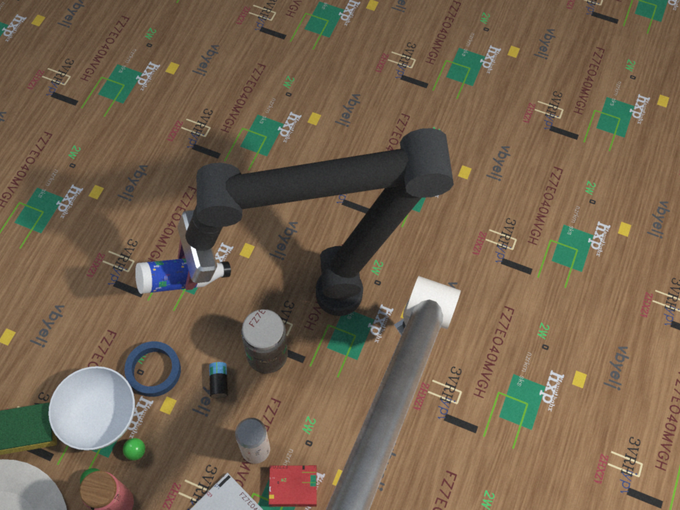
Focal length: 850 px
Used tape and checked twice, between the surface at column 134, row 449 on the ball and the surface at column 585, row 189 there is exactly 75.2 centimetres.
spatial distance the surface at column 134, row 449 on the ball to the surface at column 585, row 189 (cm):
75.2
